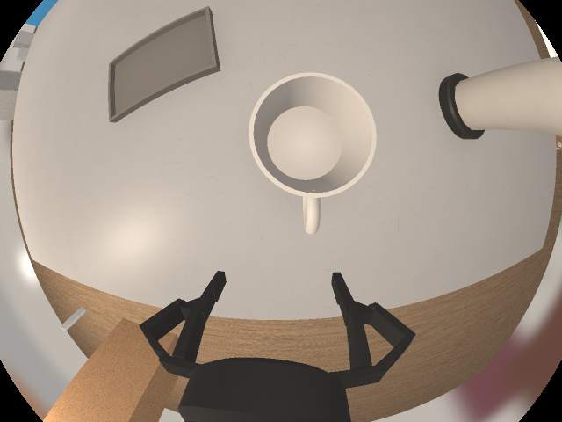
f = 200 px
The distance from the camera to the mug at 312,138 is 7.3 in.
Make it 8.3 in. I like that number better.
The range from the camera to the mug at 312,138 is 7.3 in.
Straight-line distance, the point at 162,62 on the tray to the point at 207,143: 5.2 in.
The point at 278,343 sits 43.3 in from the camera.
